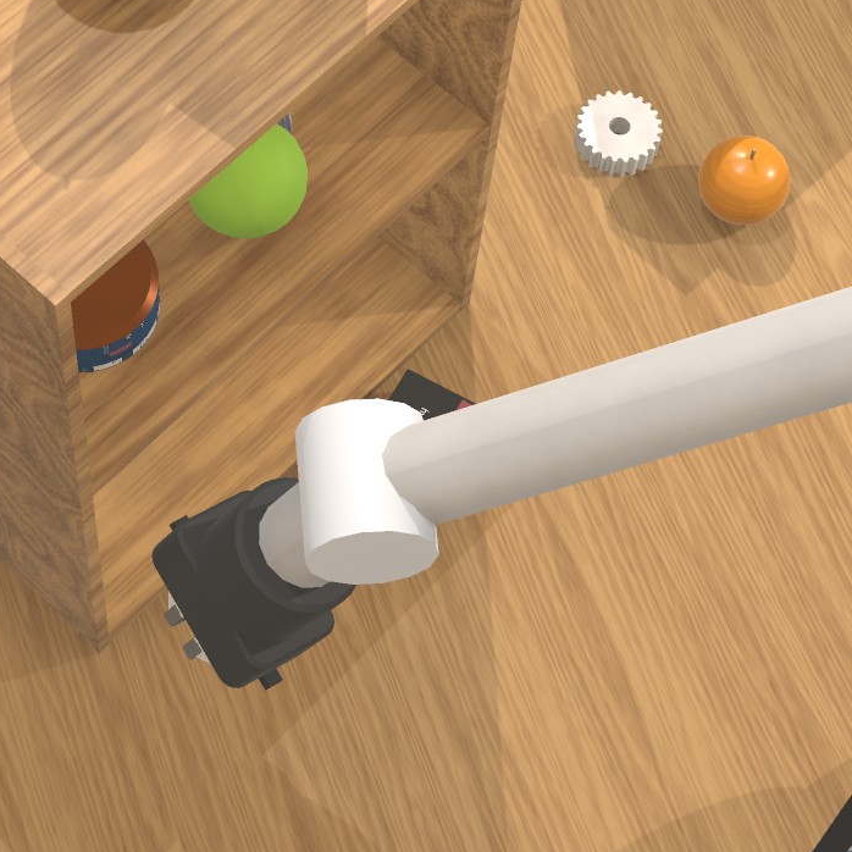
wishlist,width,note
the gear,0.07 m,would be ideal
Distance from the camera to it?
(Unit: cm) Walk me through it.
Actual size: about 5.6 cm
Edges: (576, 123), (658, 143)
Size in pixels = sqrt((658 - 576)^2 + (143 - 123)^2) = 84 px
Focal length: about 2470 px
Depth = focal length * actual size / size in pixels = 2470 * 5.6 / 84 = 164.7 cm
